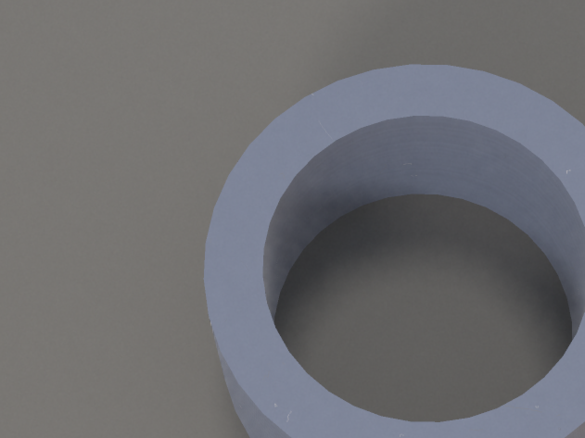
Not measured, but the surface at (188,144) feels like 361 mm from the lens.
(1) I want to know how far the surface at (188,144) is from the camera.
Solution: ~519 mm
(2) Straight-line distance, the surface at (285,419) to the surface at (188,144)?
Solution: ~106 mm
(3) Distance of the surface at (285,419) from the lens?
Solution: ~440 mm
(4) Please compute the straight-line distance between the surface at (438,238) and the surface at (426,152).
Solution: ~30 mm
